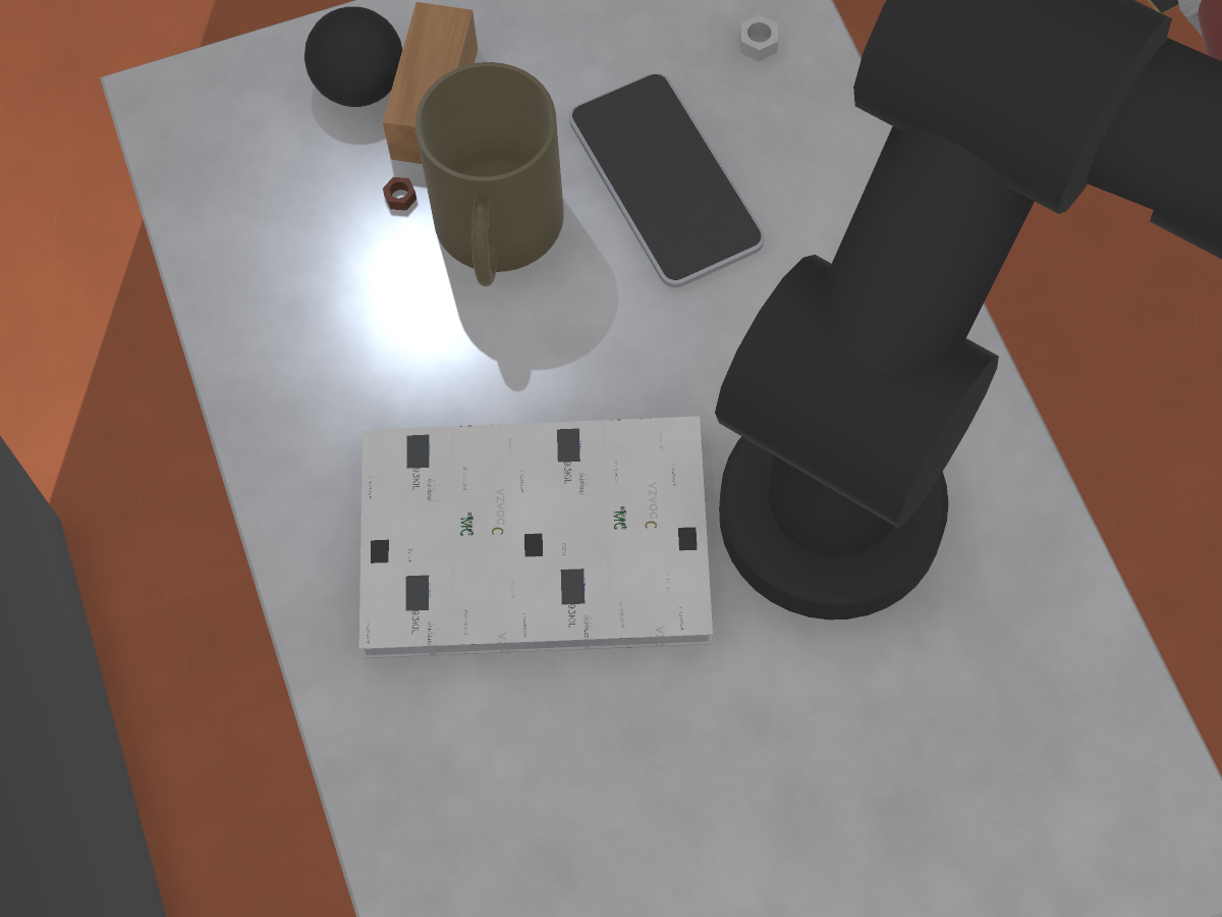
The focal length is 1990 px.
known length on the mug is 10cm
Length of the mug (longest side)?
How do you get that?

Real size = 10.0 cm (as stated)
So the length is 10.0 cm.
